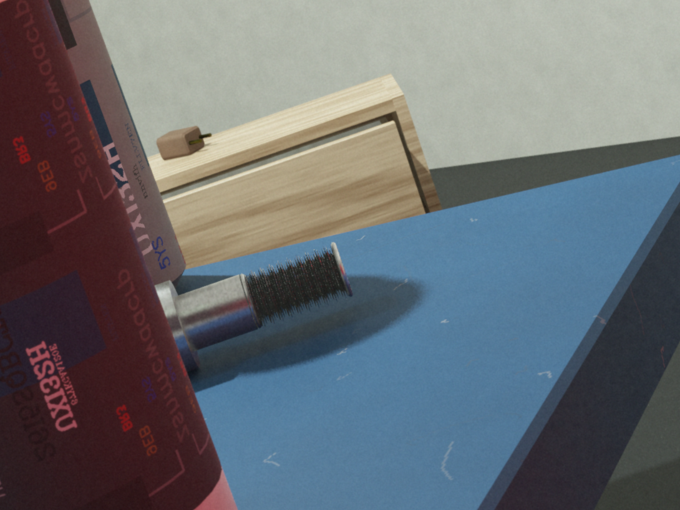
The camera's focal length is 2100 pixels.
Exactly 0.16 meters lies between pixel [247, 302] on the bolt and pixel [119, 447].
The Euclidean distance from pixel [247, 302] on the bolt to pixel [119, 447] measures 0.16 meters.
